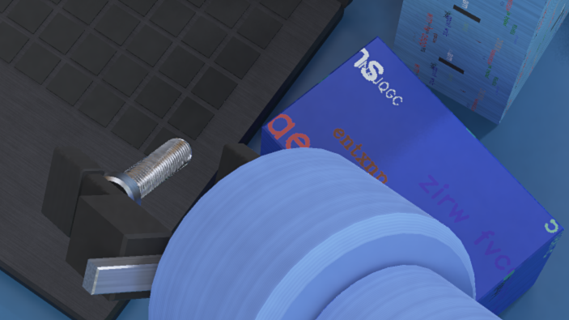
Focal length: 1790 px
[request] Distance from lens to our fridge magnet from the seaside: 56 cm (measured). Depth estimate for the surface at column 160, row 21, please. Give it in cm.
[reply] 85.9
